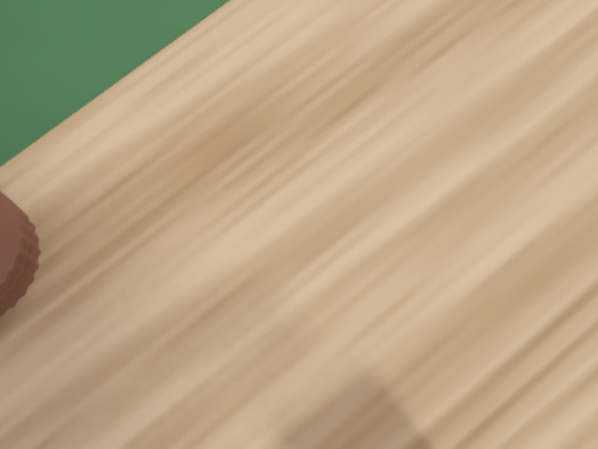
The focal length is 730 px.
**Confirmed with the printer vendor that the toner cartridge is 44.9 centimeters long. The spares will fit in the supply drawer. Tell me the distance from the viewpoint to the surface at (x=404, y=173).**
About 20 centimeters.

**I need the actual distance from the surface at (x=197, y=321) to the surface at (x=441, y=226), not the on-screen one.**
About 6.7 centimeters.

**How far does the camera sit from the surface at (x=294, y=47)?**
About 21.6 centimeters.

